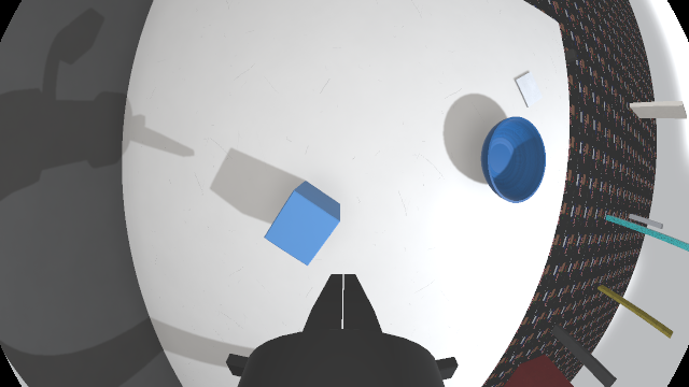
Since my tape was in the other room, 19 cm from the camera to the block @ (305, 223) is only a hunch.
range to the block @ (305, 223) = 21.4 cm
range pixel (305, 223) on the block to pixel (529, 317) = 220 cm
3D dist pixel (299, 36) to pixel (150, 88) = 25.3 cm
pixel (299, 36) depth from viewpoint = 25.2 cm
